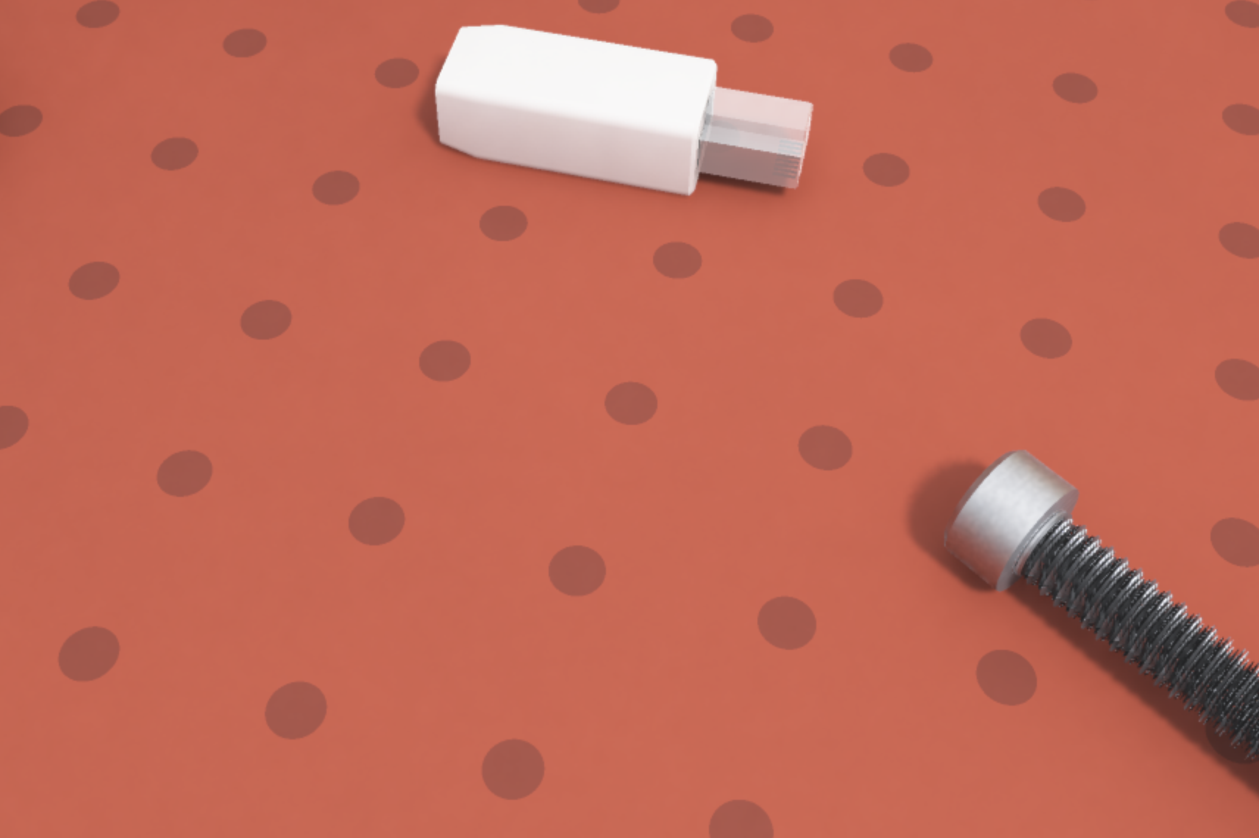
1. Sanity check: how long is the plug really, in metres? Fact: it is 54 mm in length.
No need to estimate: it's 0.054 meters.
